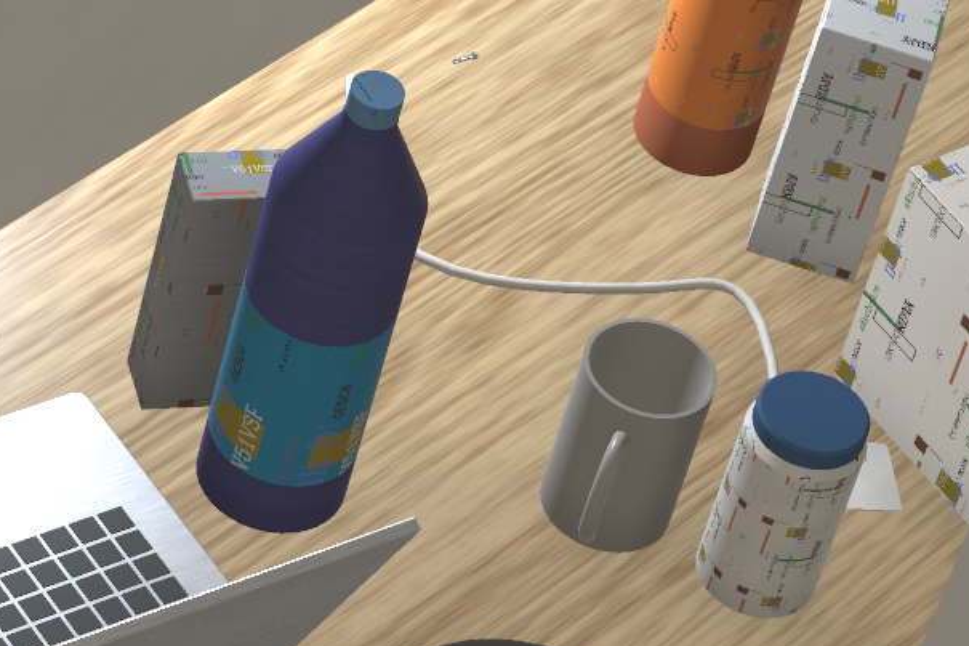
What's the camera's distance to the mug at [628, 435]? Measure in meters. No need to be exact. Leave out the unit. 3.6
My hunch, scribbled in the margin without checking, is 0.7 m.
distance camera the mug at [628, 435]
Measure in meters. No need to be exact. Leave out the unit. 3.6
